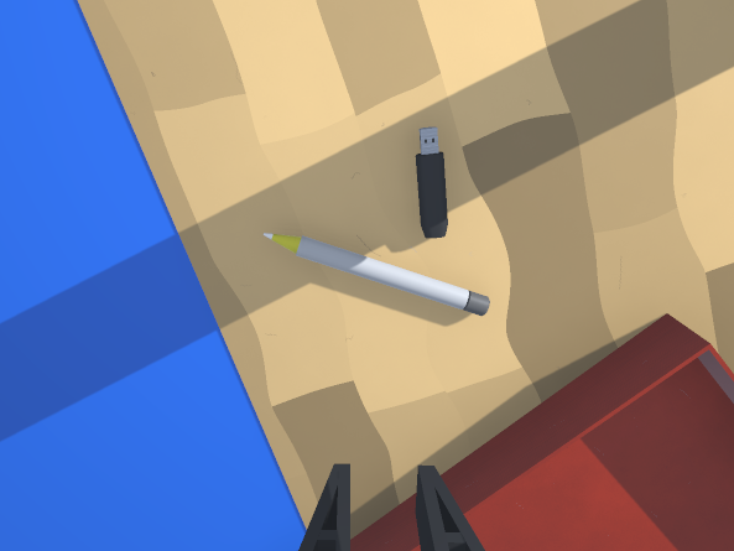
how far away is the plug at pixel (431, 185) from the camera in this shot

27.8 cm

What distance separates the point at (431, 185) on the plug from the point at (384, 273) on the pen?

4.9 cm

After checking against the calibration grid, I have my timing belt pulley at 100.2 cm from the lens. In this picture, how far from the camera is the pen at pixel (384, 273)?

29.1 cm

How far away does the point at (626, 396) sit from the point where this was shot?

28.6 cm

